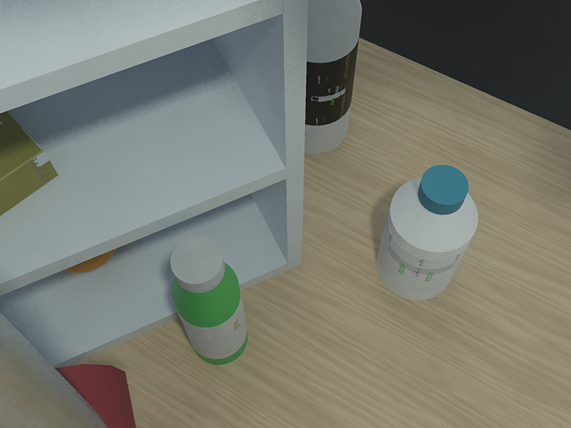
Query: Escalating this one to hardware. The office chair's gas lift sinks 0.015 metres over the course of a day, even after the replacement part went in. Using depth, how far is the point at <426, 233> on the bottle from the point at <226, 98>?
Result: ~0.156 metres
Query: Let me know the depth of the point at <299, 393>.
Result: ~0.476 metres
